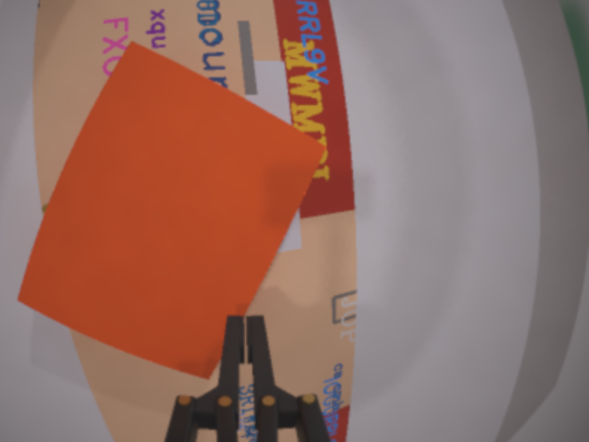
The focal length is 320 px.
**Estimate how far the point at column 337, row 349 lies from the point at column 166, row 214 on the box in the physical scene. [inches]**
about 7.3 in

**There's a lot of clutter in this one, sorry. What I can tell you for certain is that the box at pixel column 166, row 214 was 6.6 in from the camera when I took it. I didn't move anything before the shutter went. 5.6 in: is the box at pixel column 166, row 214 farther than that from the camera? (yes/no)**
yes

